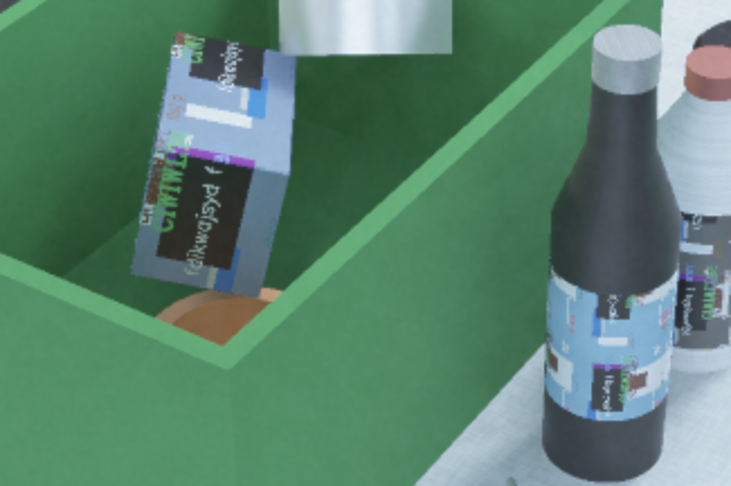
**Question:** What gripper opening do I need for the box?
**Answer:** 2.6 in

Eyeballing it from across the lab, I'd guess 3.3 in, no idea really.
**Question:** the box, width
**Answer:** 2.6 in

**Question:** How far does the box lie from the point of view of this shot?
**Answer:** 40.6 in

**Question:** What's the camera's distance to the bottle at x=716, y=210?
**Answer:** 41.1 in

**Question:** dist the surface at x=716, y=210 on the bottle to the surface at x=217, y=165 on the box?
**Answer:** 9.6 in

